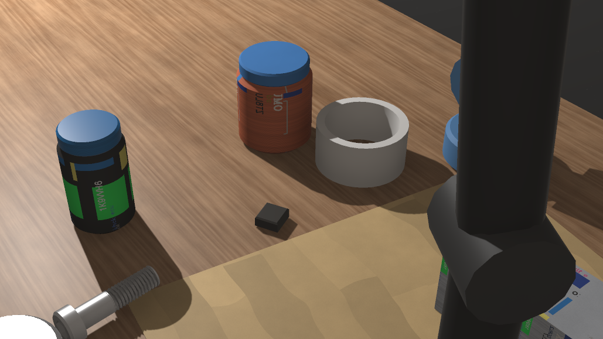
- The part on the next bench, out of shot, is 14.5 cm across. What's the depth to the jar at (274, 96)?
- 80 cm
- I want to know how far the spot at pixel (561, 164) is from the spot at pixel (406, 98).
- 19.4 cm
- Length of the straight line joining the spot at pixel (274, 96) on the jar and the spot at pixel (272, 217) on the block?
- 12.8 cm
